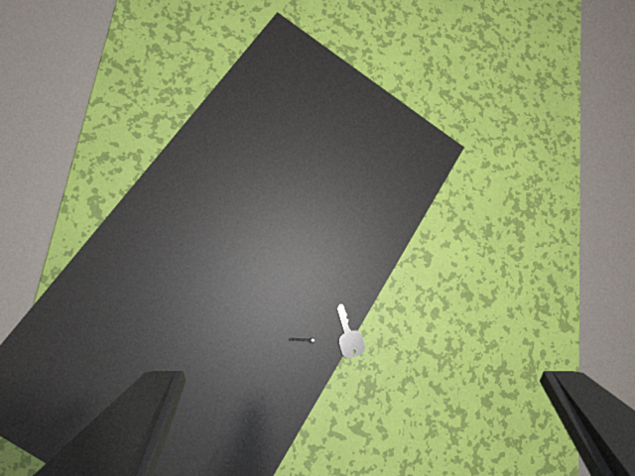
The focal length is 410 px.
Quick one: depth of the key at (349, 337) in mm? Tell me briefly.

404 mm, roughly.

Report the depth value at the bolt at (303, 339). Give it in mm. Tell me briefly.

394 mm, roughly.

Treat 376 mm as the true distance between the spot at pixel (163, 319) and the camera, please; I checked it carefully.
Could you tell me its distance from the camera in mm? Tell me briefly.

It's 376 mm away.

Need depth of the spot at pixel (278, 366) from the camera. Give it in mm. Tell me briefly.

389 mm.

